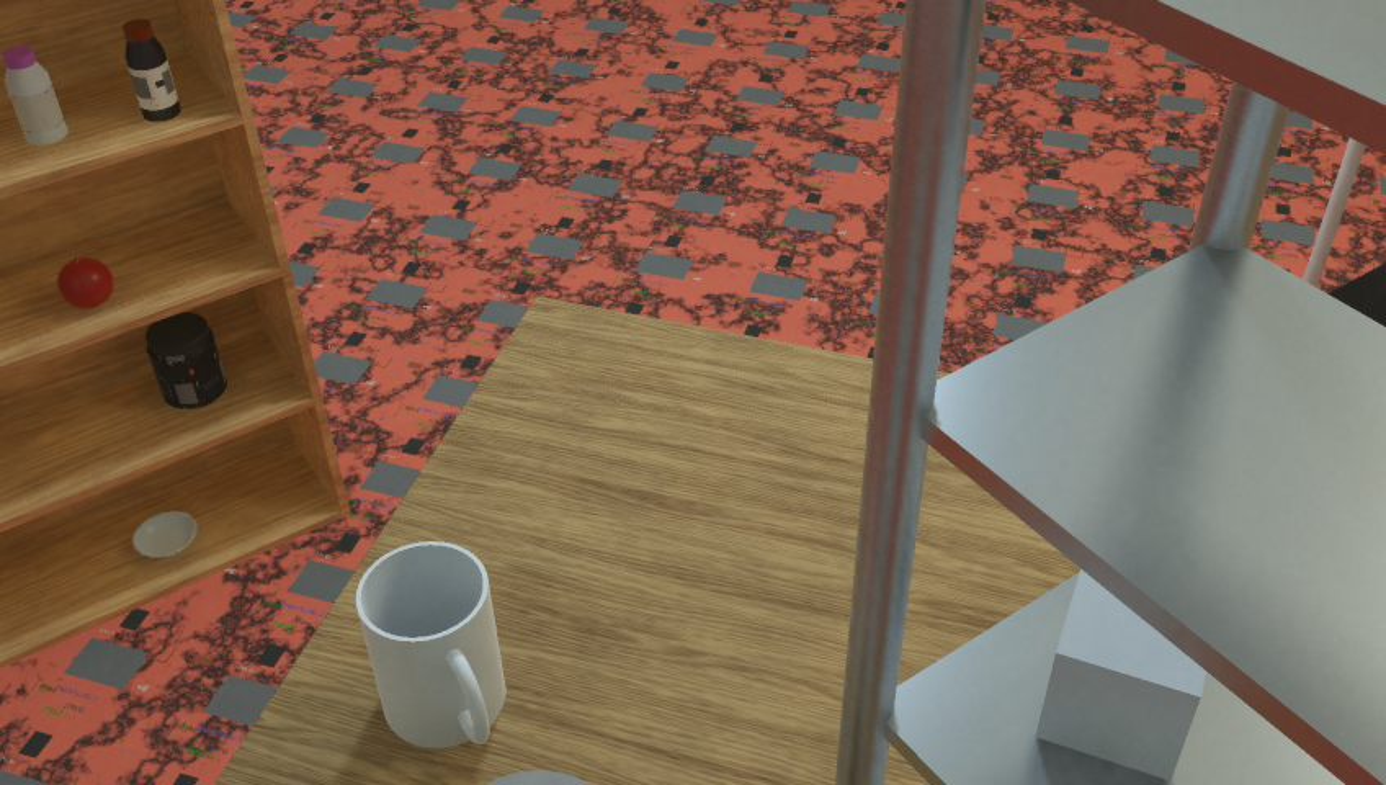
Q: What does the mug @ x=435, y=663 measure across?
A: About 3.1 in.
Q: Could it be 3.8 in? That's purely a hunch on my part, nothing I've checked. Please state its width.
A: About 3.1 in.
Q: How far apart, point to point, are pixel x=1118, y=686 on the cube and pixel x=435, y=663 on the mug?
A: About 19 in.
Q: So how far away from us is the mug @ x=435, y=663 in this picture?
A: About 34.1 in.
